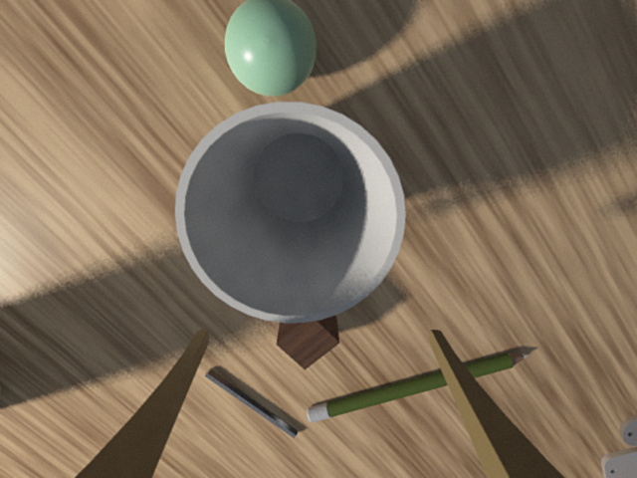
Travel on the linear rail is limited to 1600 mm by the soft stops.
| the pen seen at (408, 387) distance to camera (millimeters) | 244 |
